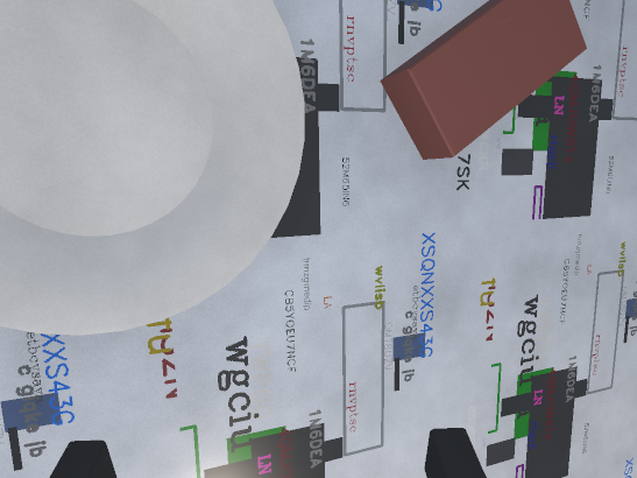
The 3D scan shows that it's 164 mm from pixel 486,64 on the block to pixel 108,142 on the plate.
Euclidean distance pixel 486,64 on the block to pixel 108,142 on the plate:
164 mm.
